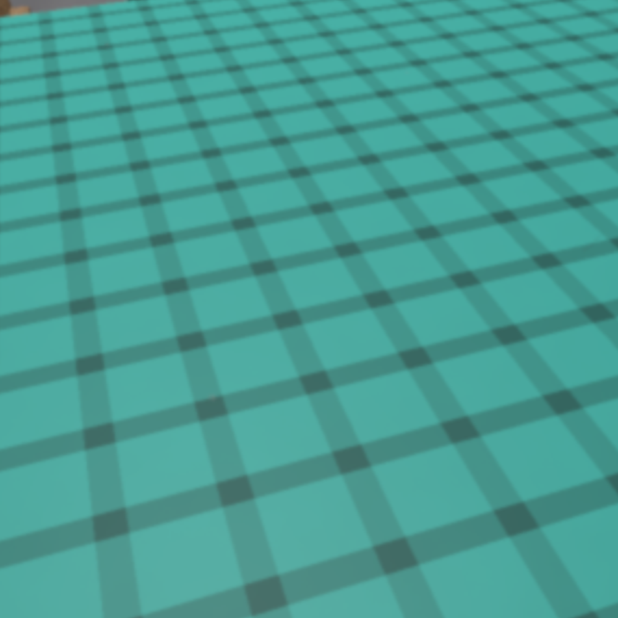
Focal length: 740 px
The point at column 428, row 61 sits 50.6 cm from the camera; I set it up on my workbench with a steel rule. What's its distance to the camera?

50.6 cm

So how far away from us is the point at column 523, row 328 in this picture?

Approximately 28.5 cm

